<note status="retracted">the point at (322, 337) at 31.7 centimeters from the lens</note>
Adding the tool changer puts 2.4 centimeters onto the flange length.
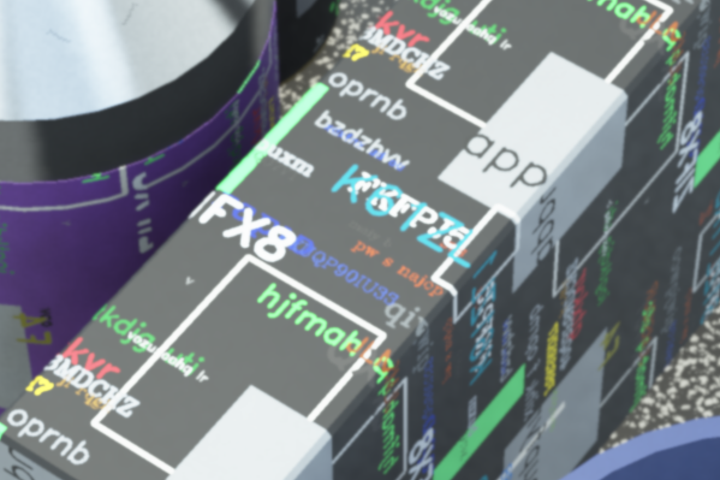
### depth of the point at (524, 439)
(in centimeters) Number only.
46.7

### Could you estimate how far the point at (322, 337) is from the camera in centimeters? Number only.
40.7

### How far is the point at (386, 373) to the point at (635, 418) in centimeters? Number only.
11.2

